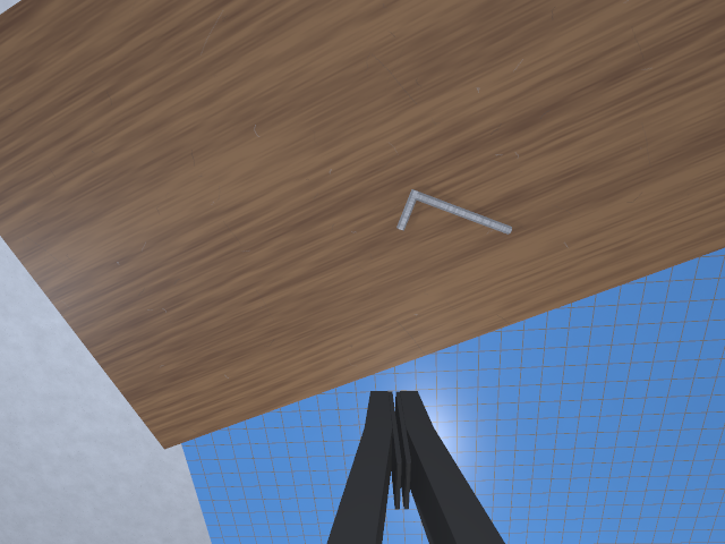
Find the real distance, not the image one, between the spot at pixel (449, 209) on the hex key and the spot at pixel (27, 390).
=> approximately 173.3 centimeters
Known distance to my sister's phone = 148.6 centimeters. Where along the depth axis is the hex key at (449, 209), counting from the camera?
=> approximately 20.5 centimeters
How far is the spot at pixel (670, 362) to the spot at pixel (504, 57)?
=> approximately 22.9 centimeters
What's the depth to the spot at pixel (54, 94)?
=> approximately 19.8 centimeters
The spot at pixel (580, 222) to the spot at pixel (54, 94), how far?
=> approximately 32 centimeters
